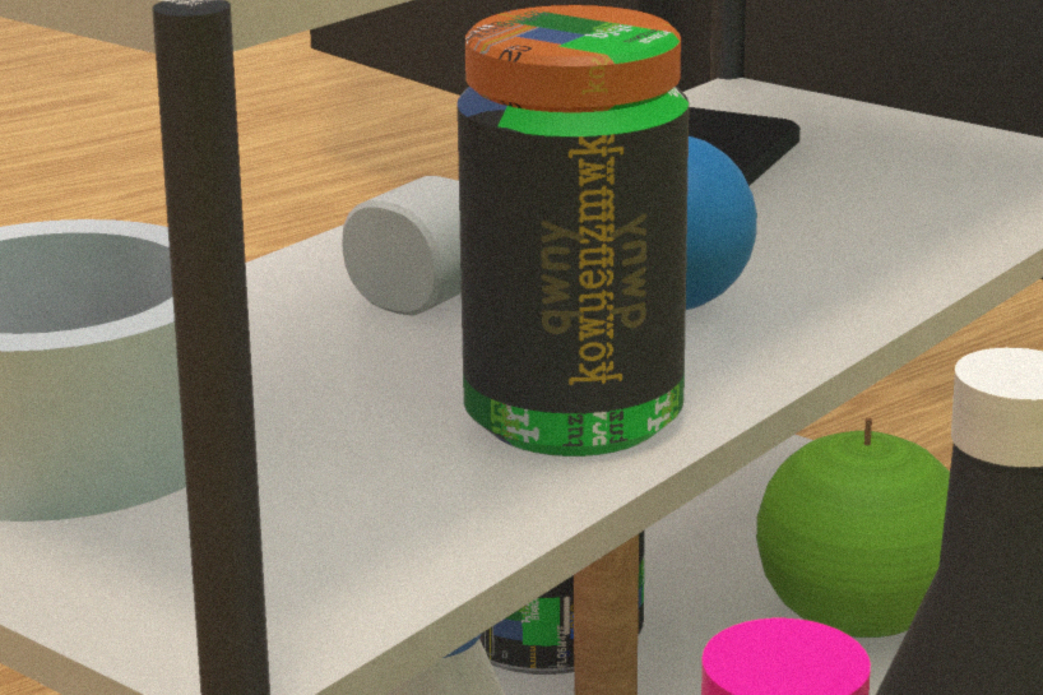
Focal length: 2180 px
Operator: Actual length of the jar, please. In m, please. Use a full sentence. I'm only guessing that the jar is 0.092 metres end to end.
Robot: The true length of the jar, not its pixel size, is 0.124 metres.
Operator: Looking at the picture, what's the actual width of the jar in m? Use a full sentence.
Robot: The jar measures 0.061 metres across.
